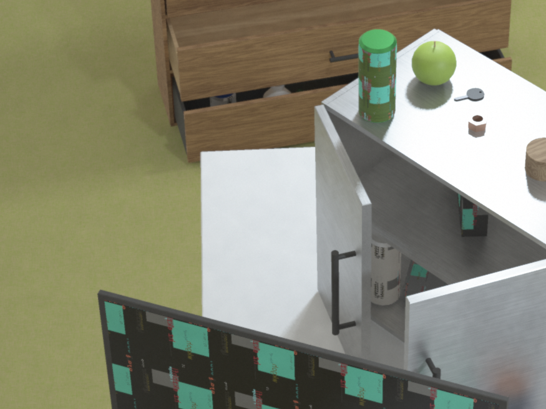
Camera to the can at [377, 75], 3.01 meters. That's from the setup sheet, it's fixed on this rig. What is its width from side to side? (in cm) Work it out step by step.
Distance ≈ 301.0 cm (as stated)
Endpoints: (359, 75), (396, 76)
Apparent size = sqrt((396 - 359)^2 + (76 - 75)^2) = 37 px
Focal length ≈ 1920 px
Physical size = distance * apparent size / focal length = 301.0 * 37 / 1920 = 5.8 cm
